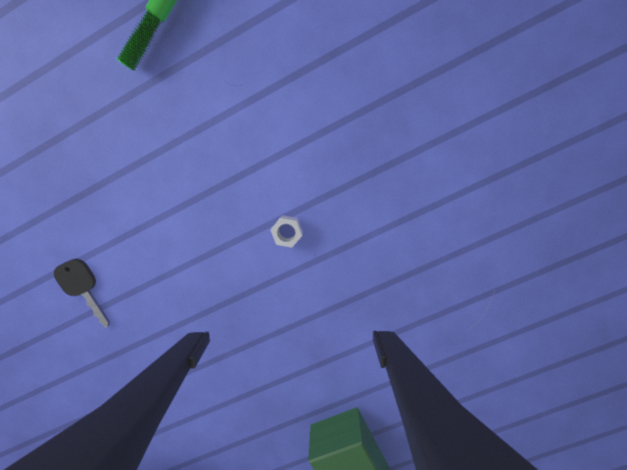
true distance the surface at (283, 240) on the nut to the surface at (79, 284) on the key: 0.161 meters
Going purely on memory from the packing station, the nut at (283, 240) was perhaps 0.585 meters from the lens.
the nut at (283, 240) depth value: 0.233 meters
